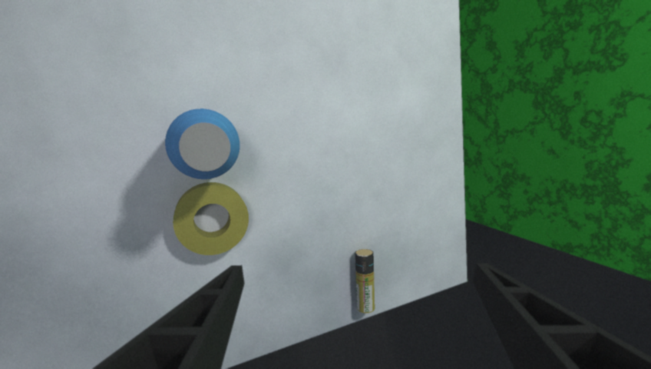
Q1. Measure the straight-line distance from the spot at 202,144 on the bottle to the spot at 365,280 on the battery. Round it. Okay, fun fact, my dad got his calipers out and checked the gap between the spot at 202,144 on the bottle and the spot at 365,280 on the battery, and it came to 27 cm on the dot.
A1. As the crow flies, the spot at 202,144 on the bottle to the spot at 365,280 on the battery is 27 cm.

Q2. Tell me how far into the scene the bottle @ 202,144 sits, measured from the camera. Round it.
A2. The distance between the lens and the bottle @ 202,144 is 23 cm.

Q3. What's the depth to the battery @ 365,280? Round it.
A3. The camera sees the battery @ 365,280 at a depth of 41 cm.

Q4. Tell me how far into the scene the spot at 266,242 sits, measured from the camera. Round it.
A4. The distance from the camera to the spot at 266,242 is 38 cm.

